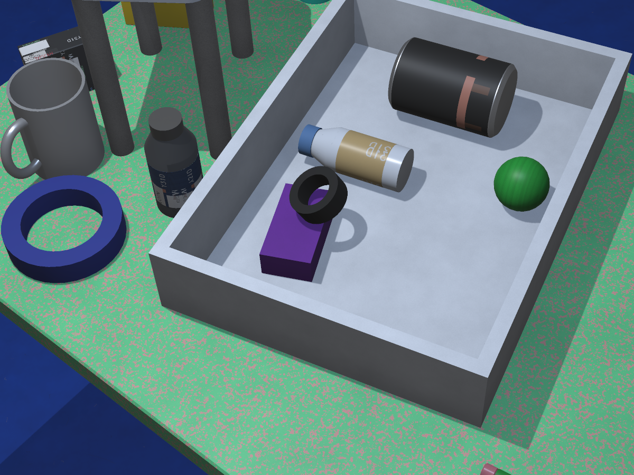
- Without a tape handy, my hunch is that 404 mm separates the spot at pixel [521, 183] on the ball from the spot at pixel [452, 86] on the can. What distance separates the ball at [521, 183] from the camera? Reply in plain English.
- About 998 mm from the camera.
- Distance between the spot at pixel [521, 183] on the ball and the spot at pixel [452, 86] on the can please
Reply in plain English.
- roughly 124 mm
